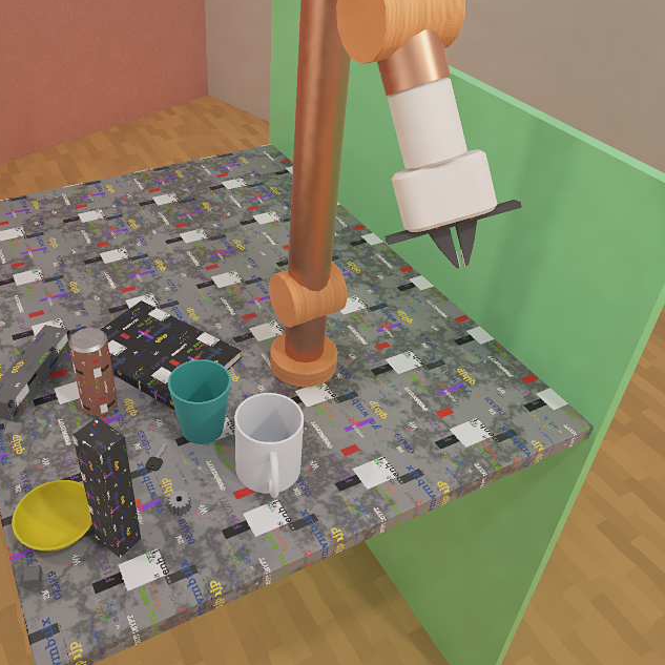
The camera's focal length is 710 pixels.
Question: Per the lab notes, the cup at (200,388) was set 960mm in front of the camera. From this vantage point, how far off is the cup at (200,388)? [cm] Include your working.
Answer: Distance = 96.0 cm, as given
There's nothing to calculate: the depth is 96.0 cm.
